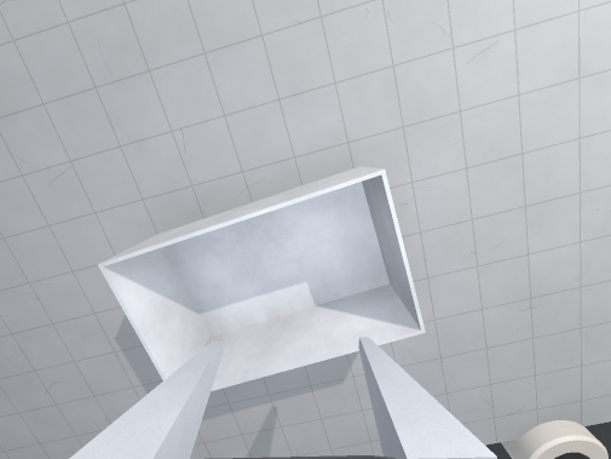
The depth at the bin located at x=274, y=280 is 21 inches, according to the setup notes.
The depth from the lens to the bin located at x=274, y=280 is 21 inches.
